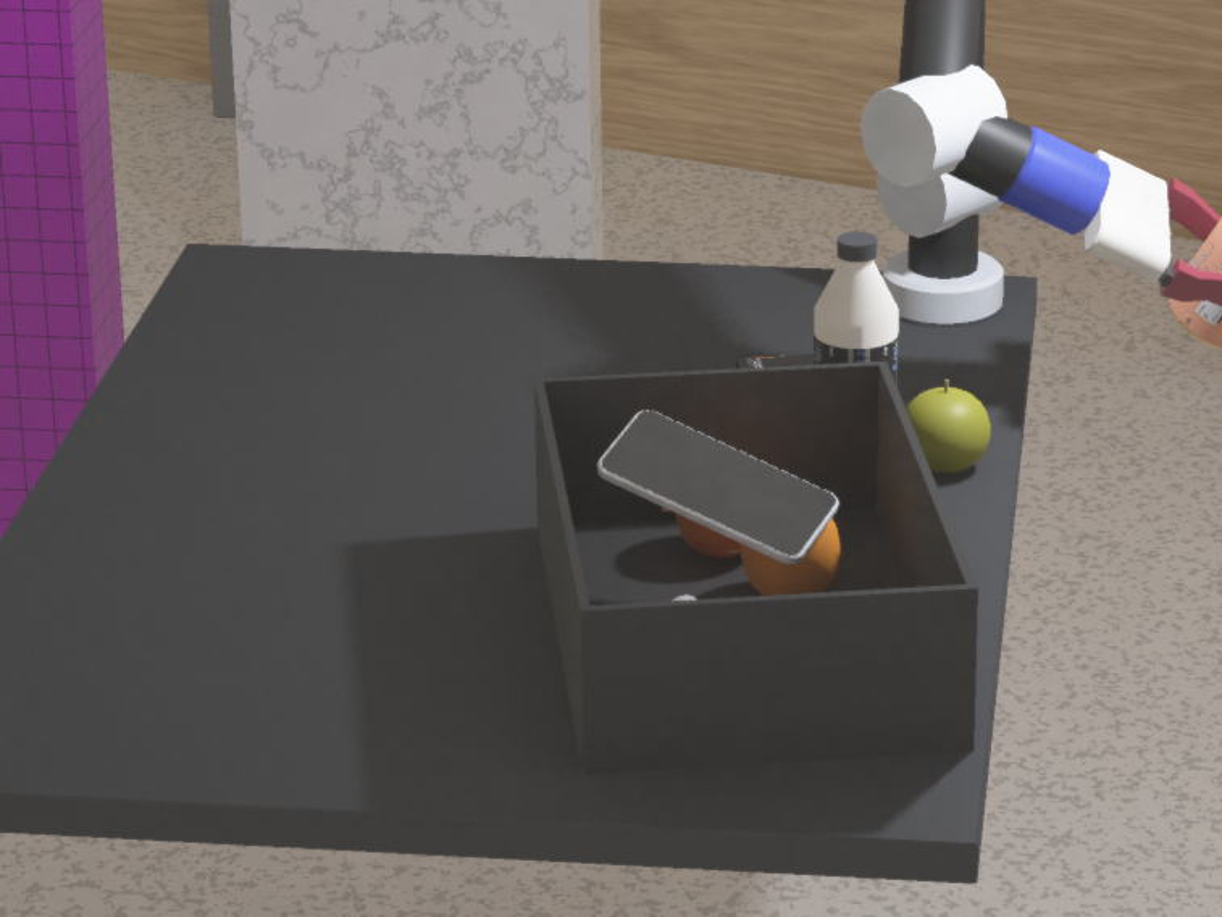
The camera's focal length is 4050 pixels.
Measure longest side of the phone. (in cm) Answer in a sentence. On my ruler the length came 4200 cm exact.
That 4200 cm doesn't fit this picture. I'd estimate 16 cm.
